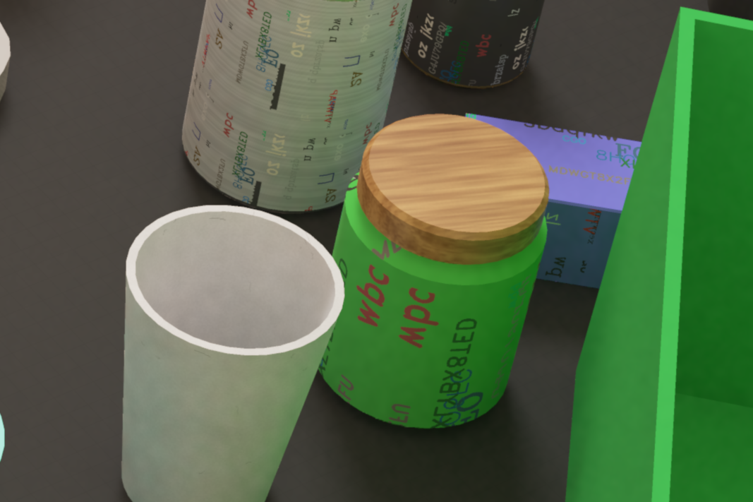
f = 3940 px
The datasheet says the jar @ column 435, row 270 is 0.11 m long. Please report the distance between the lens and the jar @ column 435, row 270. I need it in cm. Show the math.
Physical size ~ 11.0 cm, as given
Edges: (399, 425), (468, 118)
Apparent size = sqrt((468 - 399)**2 + (425 - 118)**2) = 315 px
Distance = focal length * physical size / apparent size = 3940 * 11.0 / 315 = 137.6 cm
